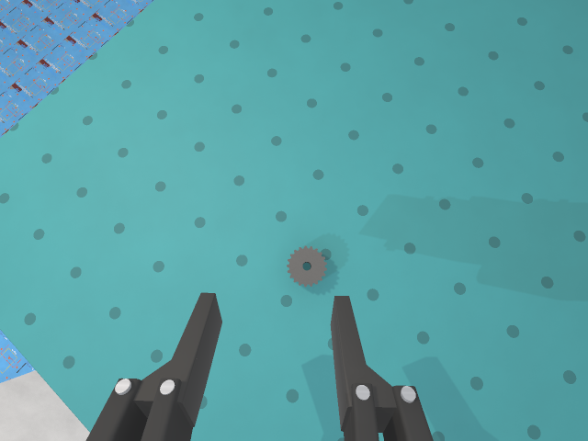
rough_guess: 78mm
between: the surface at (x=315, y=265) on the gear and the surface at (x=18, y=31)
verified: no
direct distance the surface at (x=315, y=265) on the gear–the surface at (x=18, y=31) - 1929mm
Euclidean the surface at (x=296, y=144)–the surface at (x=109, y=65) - 186mm
